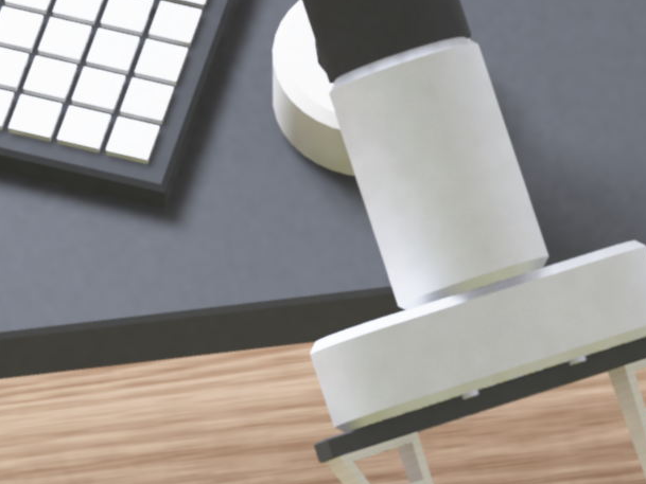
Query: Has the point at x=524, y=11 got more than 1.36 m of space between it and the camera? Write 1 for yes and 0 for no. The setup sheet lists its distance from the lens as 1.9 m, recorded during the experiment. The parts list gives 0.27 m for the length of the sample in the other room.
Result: 1.
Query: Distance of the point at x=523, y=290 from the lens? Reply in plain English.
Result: That's 1.4 m.
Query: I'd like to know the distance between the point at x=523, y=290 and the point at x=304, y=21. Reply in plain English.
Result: I get 0.47 m.
